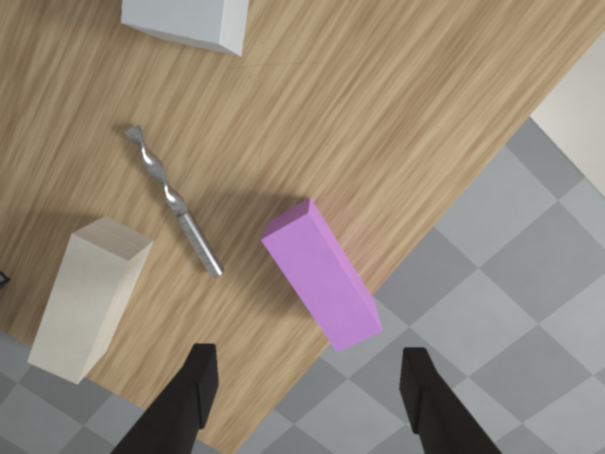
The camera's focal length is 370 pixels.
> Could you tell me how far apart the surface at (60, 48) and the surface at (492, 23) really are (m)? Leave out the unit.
0.226
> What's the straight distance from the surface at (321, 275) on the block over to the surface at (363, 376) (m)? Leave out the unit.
0.104
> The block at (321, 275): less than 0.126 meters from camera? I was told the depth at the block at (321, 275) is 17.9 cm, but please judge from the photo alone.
no
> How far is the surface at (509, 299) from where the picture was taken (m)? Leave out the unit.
0.232
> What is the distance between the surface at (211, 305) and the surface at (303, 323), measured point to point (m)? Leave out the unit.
0.062
